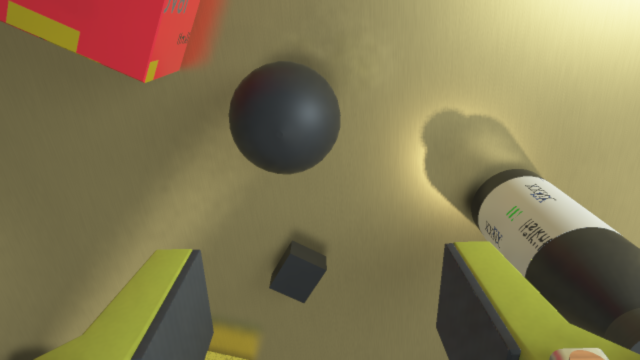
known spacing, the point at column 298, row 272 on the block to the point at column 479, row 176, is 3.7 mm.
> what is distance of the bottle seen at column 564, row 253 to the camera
It's about 193 mm away.
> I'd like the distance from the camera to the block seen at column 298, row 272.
Estimated at 293 mm.
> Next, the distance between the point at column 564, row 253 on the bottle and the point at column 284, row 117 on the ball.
That's roughly 157 mm.
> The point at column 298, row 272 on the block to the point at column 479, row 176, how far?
It looks closer to 153 mm, so I'd double-check that 3.7 mm.
